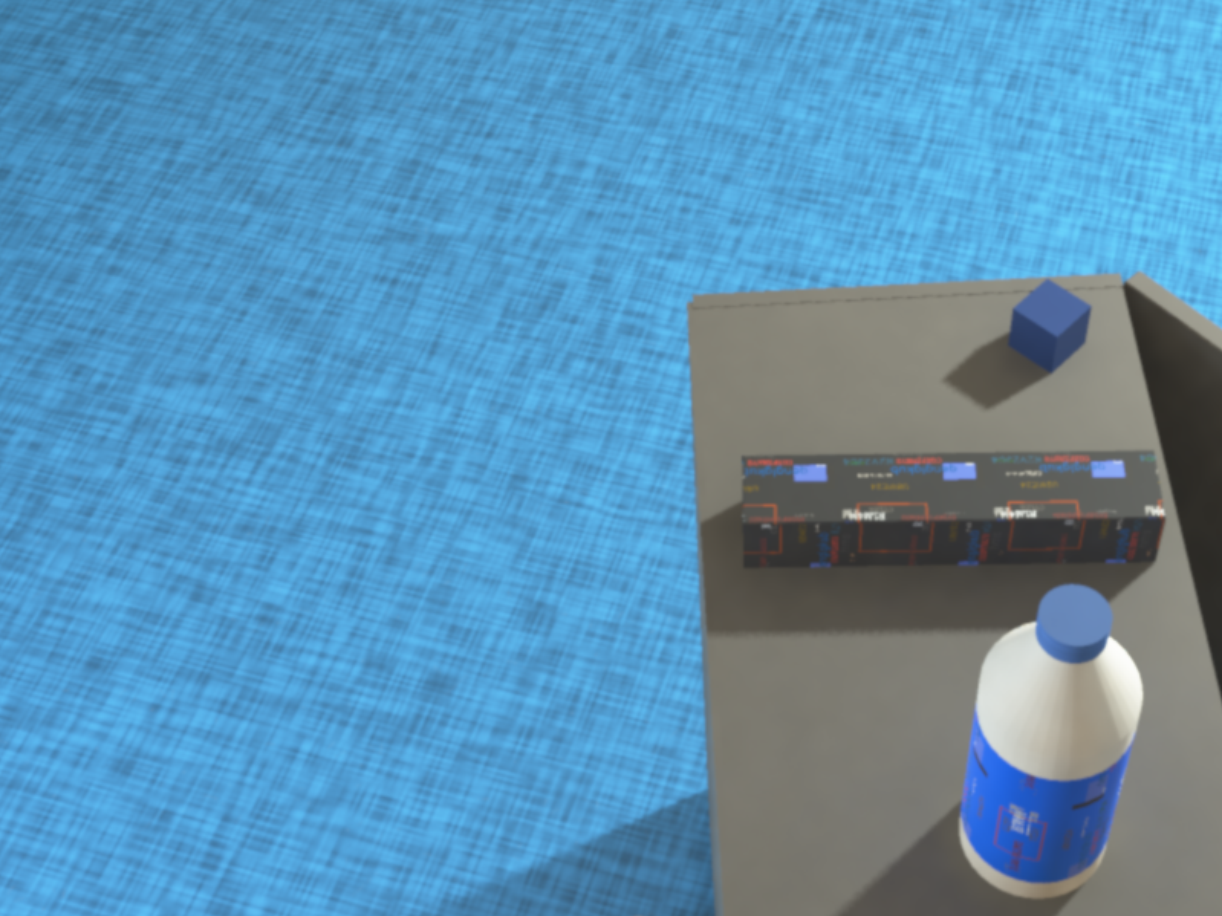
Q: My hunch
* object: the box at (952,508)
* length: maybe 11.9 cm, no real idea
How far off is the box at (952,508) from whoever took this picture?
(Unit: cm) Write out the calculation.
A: Actual span ≈ 21.2 cm
Edge pixels: (744, 511), (1163, 506)
Apparent span = sqrt((1163 - 744)^2 + (511 - 506)^2) = 419 px
Focal length ≈ 2120 px
Distance = focal length * actual span / apparent span = 2120 * 21.2 / 419 = 107.3 cm
